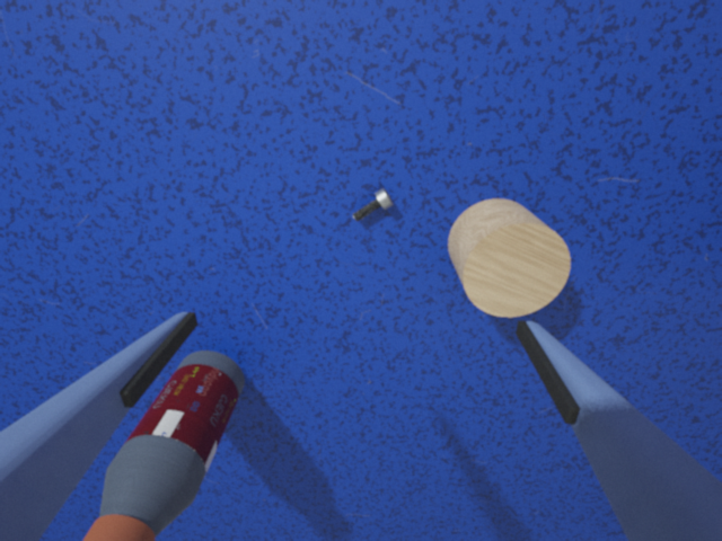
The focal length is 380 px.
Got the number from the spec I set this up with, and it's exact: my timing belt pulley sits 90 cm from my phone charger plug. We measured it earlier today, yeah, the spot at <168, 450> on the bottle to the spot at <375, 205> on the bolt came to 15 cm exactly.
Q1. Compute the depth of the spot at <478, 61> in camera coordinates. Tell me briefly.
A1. 16.4 cm.

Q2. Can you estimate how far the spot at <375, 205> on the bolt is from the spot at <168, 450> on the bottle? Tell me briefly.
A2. It's 15 cm.

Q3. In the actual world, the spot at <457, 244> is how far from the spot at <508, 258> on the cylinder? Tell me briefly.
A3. Straight line: 2.6 cm.

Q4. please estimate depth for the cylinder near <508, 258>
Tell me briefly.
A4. 16.3 cm.

